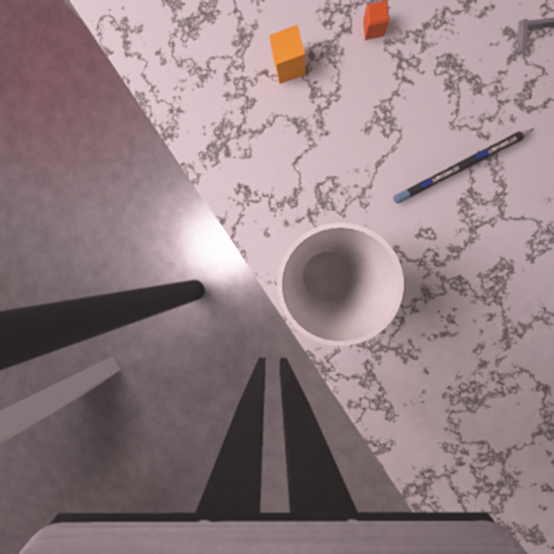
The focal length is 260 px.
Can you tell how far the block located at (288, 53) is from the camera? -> About 22.6 centimeters.
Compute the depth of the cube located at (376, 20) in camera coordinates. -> About 22.3 centimeters.
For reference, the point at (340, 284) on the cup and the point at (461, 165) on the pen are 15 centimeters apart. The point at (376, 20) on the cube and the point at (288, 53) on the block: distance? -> About 8.1 centimeters.
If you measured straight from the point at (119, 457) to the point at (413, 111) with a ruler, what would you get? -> About 161.2 centimeters.
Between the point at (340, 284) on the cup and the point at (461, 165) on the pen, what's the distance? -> 15 centimeters.
